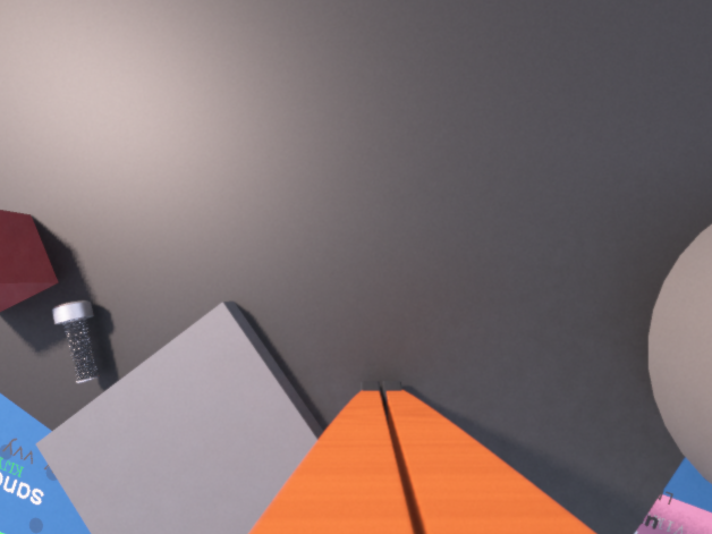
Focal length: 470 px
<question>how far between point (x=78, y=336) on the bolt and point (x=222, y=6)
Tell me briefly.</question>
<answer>About 13.2 cm.</answer>
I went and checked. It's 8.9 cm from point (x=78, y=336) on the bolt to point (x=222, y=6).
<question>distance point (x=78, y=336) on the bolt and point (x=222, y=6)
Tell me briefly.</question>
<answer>According to the information above, 8.9 cm.</answer>
